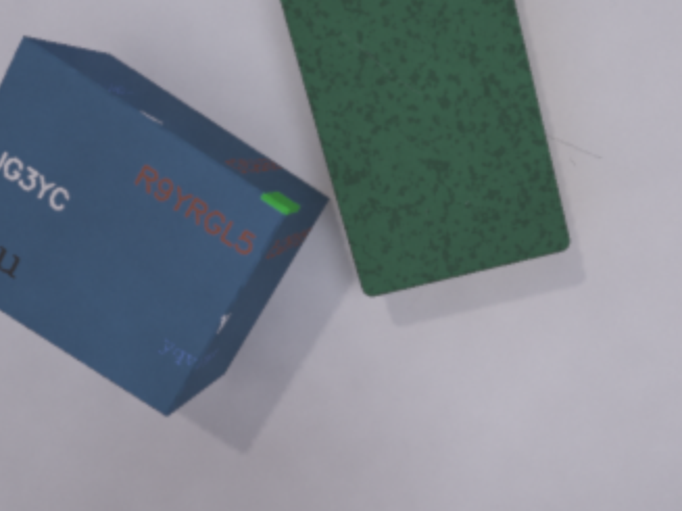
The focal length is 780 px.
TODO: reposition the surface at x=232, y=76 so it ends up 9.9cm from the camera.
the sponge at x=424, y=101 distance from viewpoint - 22.2cm.
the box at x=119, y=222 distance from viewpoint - 22.7cm.
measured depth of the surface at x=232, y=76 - 26cm.
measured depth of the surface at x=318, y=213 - 25.4cm.
